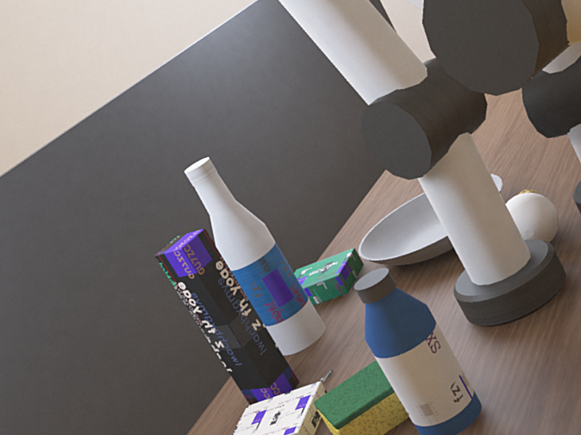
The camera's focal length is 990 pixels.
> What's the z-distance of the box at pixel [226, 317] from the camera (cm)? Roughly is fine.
96 cm
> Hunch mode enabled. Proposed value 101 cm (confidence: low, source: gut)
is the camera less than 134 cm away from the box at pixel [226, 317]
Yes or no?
Yes
